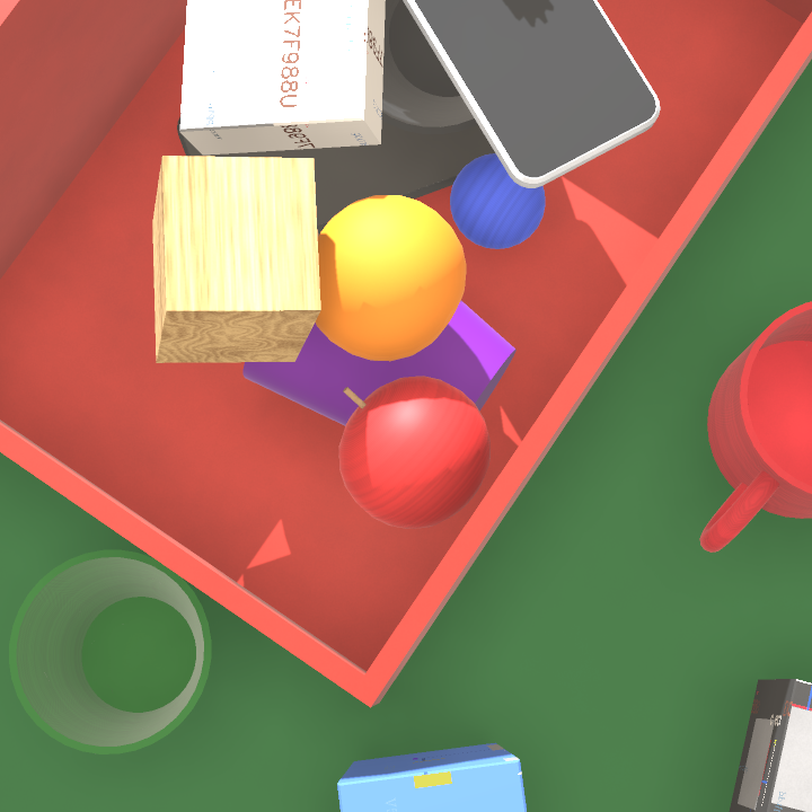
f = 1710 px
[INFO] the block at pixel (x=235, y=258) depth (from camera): 61.3 centimeters.
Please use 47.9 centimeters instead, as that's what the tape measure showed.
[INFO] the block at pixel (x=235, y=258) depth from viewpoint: 47.9 centimeters.
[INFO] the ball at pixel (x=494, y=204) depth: 58.3 centimeters.
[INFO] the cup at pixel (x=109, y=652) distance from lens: 59 centimeters.
